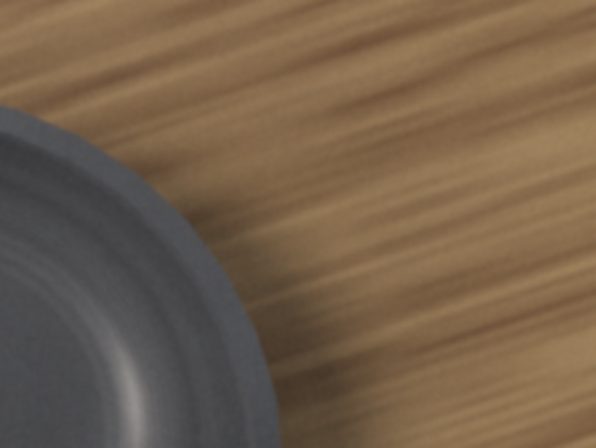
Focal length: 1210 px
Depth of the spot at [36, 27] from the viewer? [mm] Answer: 159
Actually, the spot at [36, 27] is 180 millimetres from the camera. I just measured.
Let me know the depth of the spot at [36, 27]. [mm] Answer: 180
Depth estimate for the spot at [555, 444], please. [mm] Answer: 199
